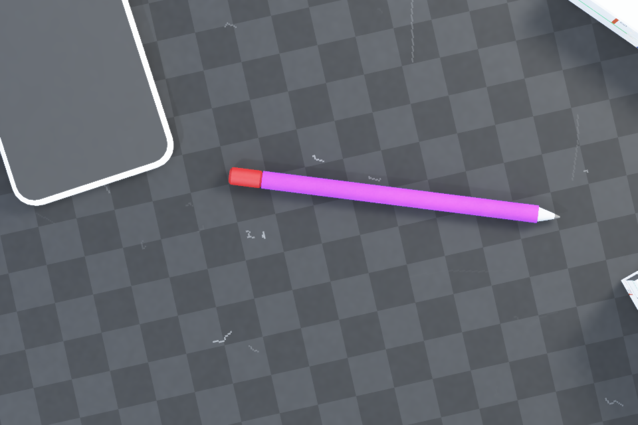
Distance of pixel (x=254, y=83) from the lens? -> 79.3 cm
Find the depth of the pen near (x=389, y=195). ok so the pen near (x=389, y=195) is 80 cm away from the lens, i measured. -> 80 cm
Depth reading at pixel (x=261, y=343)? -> 80.6 cm
